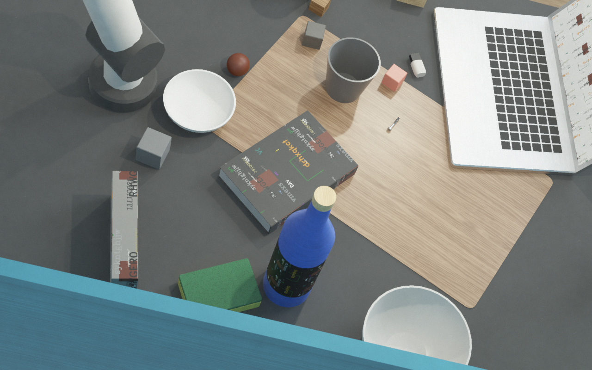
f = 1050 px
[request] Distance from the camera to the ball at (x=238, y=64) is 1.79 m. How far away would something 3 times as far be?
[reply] 5.37 m
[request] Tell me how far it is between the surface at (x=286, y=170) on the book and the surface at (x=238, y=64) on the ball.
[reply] 0.21 m
